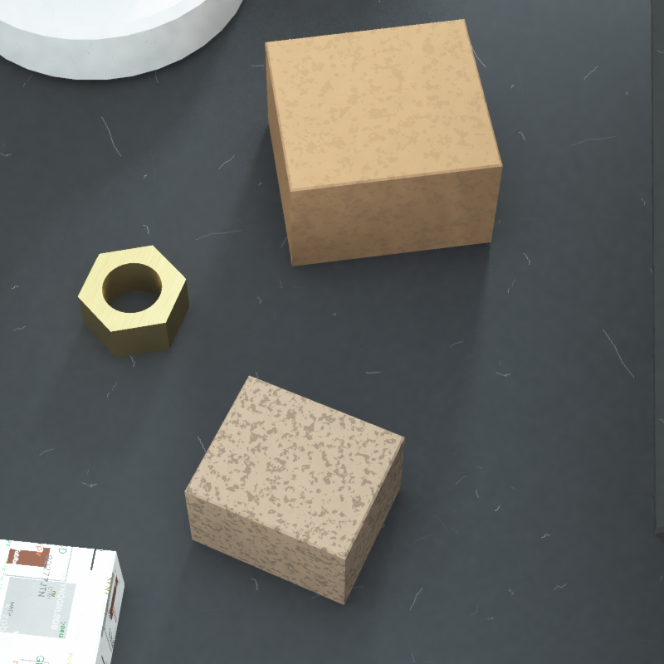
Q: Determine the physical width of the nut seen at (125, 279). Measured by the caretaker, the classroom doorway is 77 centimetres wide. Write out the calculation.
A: Depth ≈ 65.6 cm
Edge pixels: (81, 310), (187, 292)
Size in the image = √((187 - 81)² + (310 - 292)²) = 108 px
Focal length ≈ 1620 px
Real size = depth × size in the image / focal length = 65.6 × 108 / 1620 = 4.4 cm
